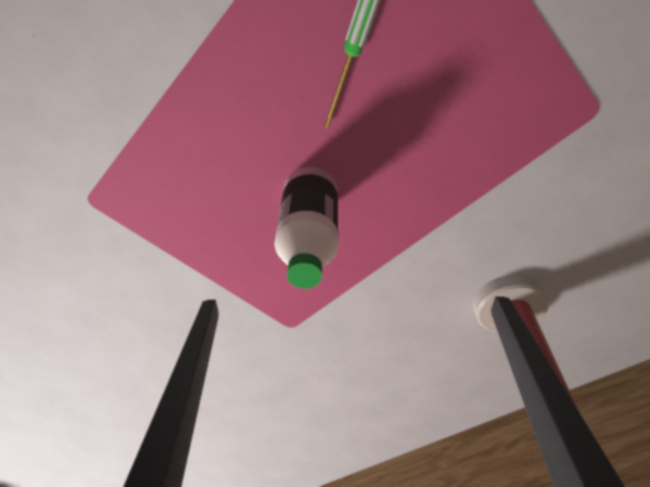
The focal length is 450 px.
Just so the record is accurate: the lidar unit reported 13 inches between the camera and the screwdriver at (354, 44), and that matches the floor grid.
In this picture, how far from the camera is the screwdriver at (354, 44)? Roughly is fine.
13 inches.

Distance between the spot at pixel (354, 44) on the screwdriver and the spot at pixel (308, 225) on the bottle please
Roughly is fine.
Approximately 5 inches.

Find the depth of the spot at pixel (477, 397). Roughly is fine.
Approximately 25 inches.

